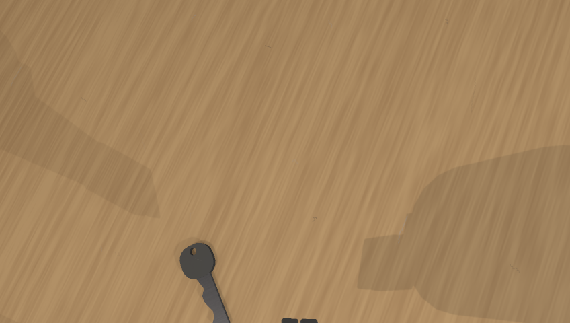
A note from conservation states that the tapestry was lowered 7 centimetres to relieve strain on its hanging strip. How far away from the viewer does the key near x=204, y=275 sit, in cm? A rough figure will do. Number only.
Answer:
23
